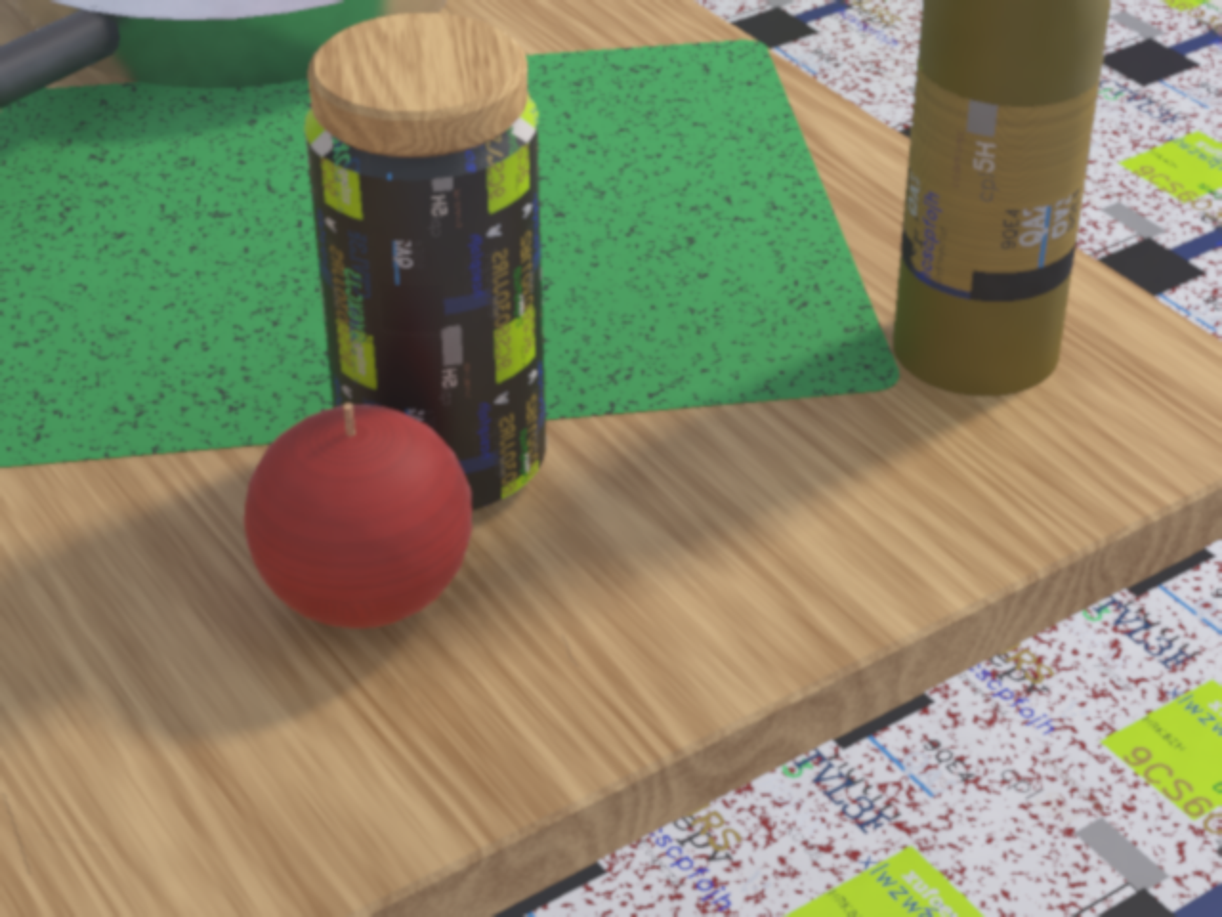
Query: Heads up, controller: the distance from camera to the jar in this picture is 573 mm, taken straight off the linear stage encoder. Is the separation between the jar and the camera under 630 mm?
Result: Yes.
